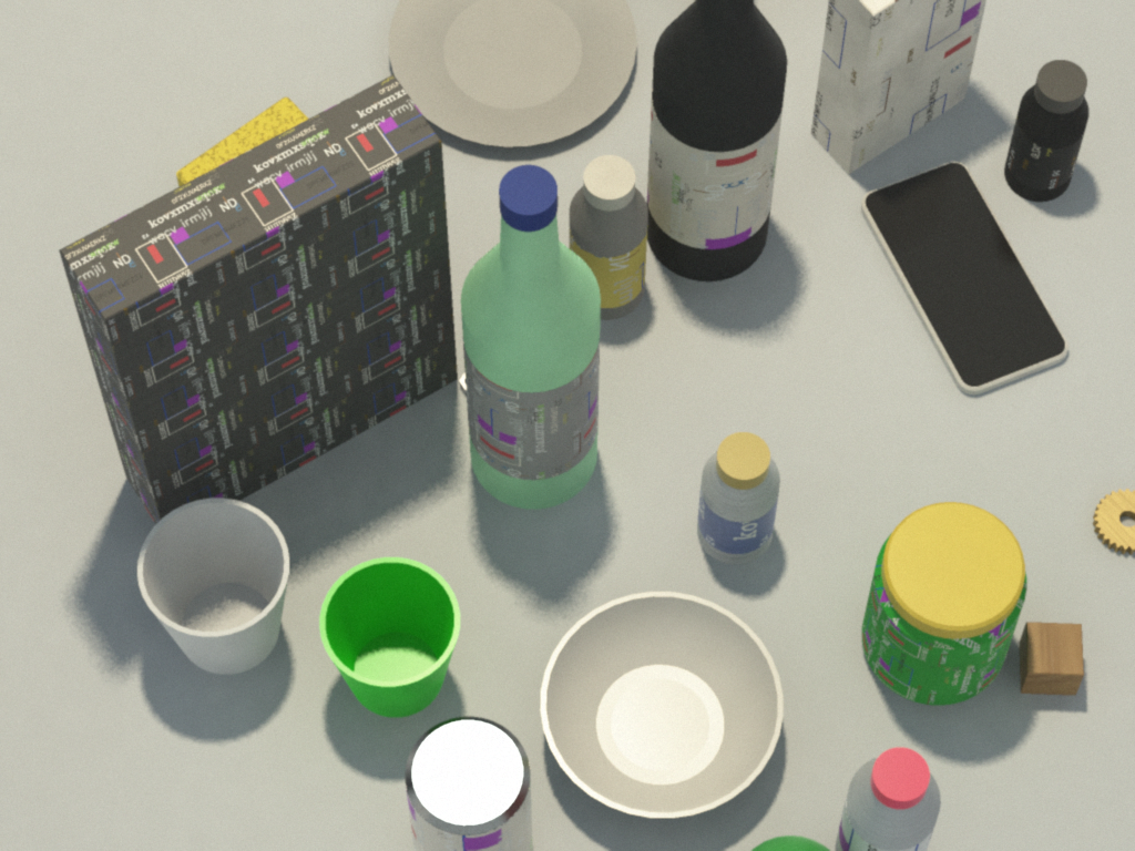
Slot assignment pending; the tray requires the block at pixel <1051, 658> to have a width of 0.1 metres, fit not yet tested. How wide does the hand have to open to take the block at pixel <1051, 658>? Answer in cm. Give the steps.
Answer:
Distance: about 172.0 cm
Edge pixels: (1019, 657), (1082, 659)
Size in pixels = sqrt((1082 - 1019)^2 + (659 - 657)^2) = 63 px
Focal length: about 3030 px
Real size = distance * size in pixels / focal length = 172.0 * 63 / 3030 = 3.6 cm
